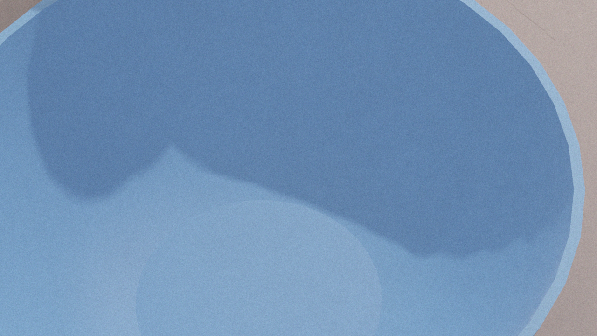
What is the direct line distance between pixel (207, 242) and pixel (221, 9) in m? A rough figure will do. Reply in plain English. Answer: Taking depth into account, pixel (207, 242) and pixel (221, 9) are 0.07 m apart.
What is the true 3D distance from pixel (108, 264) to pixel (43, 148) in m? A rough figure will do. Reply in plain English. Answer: Measured point to point, pixel (108, 264) and pixel (43, 148) are 0.04 m apart.
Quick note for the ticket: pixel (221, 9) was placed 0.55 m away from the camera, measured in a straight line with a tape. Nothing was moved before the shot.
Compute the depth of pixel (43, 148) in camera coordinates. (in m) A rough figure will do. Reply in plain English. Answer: Seen from the camera, pixel (43, 148) lies at a depth of 0.53 m.
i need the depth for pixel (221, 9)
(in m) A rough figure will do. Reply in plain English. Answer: The distance from the camera to pixel (221, 9) is 0.55 m.
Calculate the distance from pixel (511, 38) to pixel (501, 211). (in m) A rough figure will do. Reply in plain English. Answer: The vector from pixel (511, 38) to pixel (501, 211) has a length of 0.05 m.
